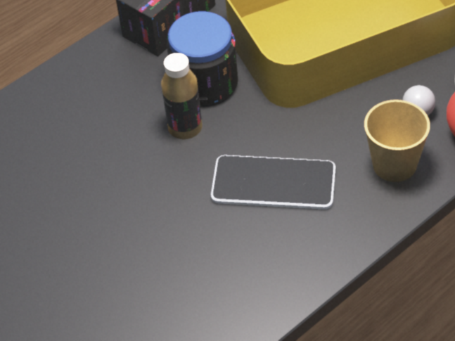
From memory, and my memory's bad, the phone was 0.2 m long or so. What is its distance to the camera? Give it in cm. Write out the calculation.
True size ≈ 15.1 cm
Opposite edges: (214, 178), (333, 185)
Size in pixels = √((333 - 214)² + (185 - 178)²) = 119 px
Focal length ≈ 1270 px
Depth = focal length × true size / size in pixels = 1270 × 15.1 / 119 = 161.2 cm
